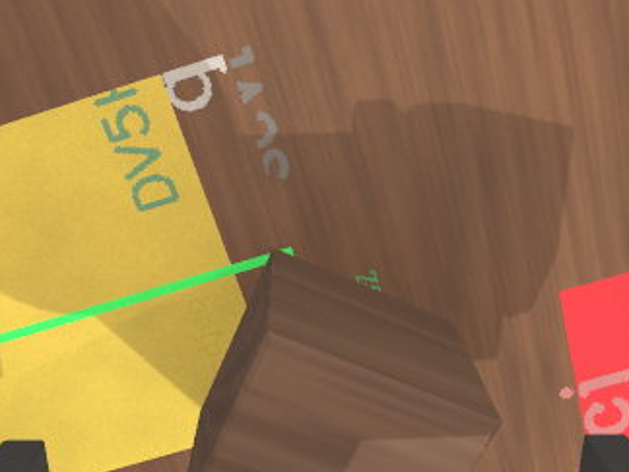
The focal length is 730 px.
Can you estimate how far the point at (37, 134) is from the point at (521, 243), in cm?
Around 10.6 cm.
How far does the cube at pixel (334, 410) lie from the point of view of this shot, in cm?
The camera is 12.4 cm from the cube at pixel (334, 410).
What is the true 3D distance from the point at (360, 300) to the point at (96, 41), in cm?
Roughly 7.3 cm.
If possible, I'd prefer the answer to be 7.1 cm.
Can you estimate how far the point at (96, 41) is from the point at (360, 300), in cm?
Straight line: 7.3 cm.
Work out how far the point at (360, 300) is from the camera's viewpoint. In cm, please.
Approximately 15.4 cm.
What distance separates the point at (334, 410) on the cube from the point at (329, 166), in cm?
Looks like 5.6 cm.
